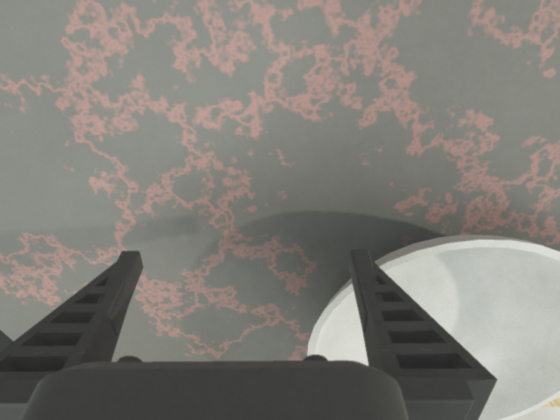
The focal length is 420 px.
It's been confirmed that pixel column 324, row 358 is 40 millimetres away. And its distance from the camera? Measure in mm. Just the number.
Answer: 40
